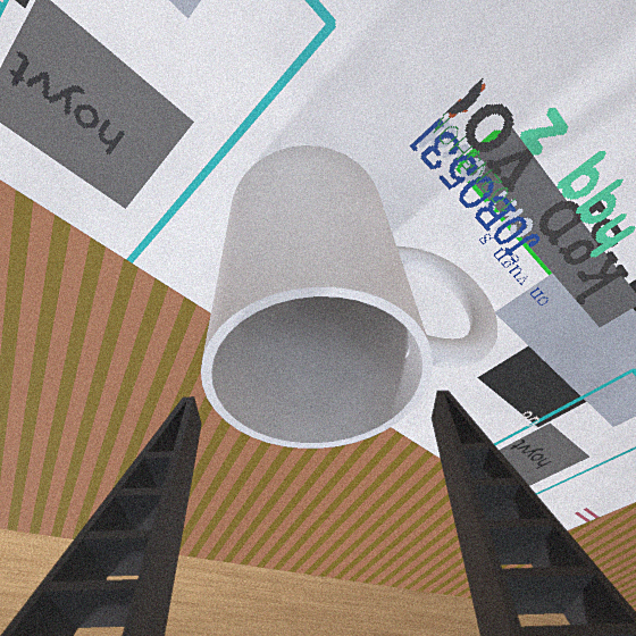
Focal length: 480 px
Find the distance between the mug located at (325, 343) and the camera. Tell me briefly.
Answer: Somewhere near 204mm.
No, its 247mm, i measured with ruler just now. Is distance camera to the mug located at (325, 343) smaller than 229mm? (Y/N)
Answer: N
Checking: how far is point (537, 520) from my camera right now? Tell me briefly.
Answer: Depth: 122mm.
